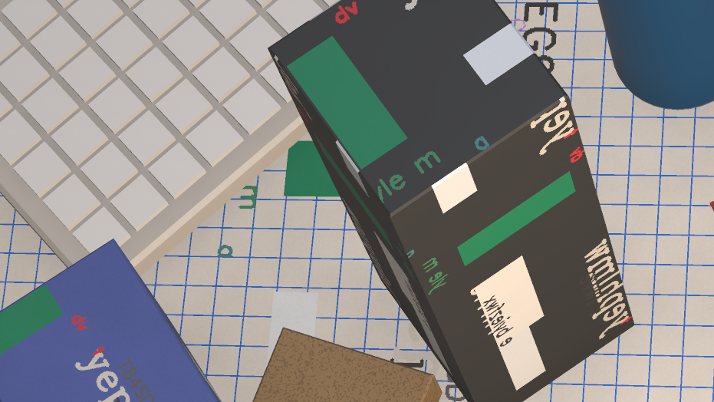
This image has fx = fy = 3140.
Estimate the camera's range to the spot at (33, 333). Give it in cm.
111.3 cm

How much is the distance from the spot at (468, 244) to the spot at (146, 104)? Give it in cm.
23.9 cm

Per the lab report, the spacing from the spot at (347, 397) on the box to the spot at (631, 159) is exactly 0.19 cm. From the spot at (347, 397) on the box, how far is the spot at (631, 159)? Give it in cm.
It looks closer to 14.4 cm, so I'd double-check that 0.19 cm.

